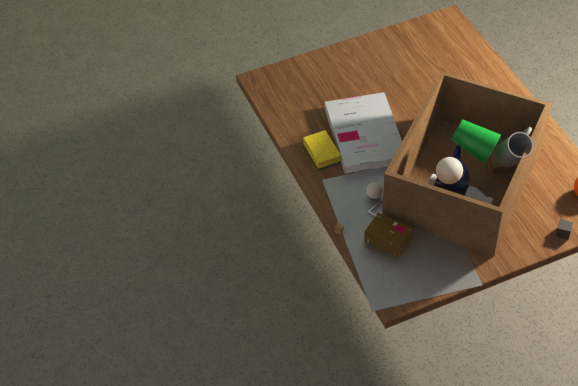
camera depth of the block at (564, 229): 9 feet
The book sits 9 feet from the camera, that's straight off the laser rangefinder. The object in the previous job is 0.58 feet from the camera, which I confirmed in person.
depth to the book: 9 feet
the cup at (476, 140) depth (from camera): 8 feet
